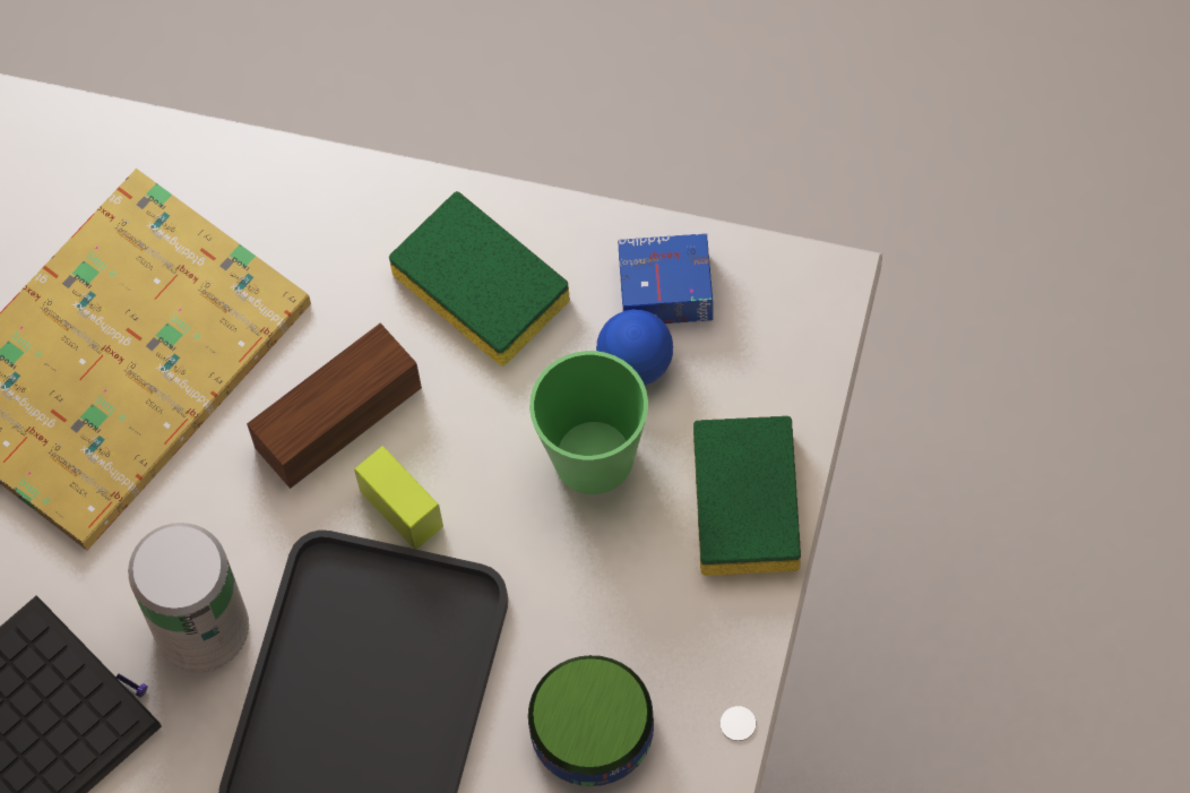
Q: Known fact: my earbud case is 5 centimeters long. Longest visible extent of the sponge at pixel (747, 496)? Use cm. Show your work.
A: Depth ≈ 245.1 cm
Opposite edges: (742, 417), (751, 572)
Apparent span = √((751 − 742)² + (572 − 417)²) = 155 px
Focal length ≈ 3510 px
True span = depth × apparent span / focal length = 245.1 × 155 / 3510 = 10.8 cm
